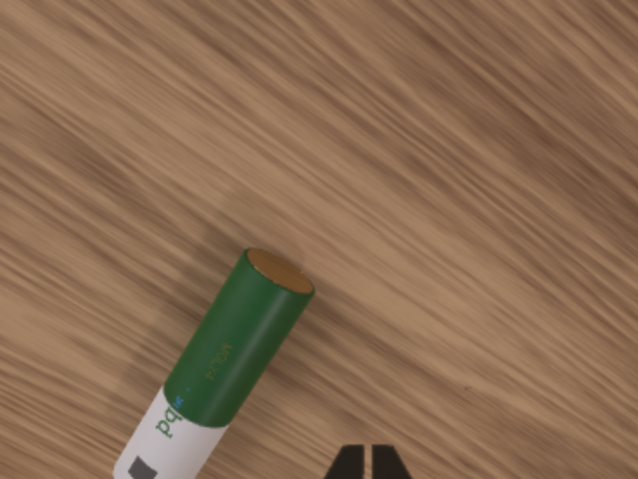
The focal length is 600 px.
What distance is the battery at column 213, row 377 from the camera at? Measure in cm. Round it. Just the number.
13
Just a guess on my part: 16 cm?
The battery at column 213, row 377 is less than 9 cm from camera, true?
no
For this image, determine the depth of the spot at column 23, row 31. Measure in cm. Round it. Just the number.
13
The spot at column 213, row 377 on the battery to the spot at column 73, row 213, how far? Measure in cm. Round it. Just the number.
5
